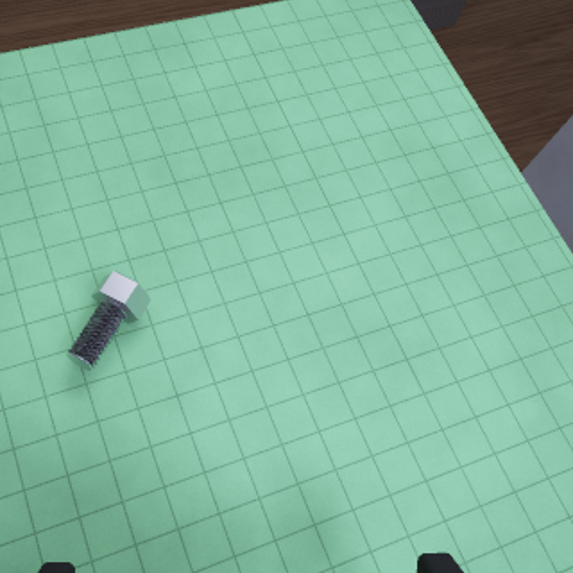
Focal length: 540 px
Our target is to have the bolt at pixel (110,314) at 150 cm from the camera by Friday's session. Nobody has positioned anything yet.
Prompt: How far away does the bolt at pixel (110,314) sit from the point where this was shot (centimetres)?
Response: 20.3

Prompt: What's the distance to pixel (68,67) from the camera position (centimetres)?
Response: 27.6

